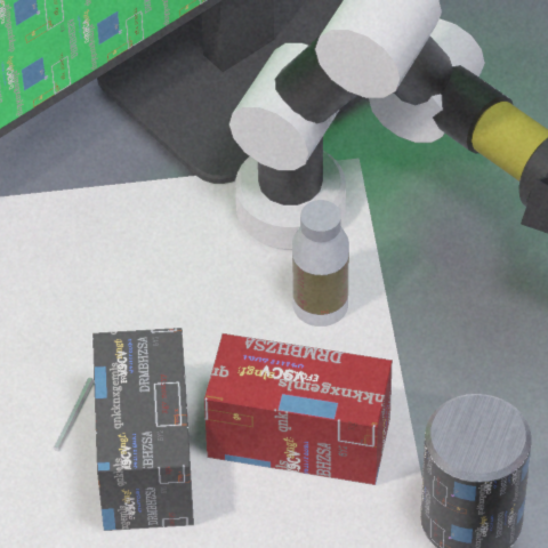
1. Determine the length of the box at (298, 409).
0.13 meters or so.
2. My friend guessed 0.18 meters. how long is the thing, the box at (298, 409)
That's around 0.13 meters.
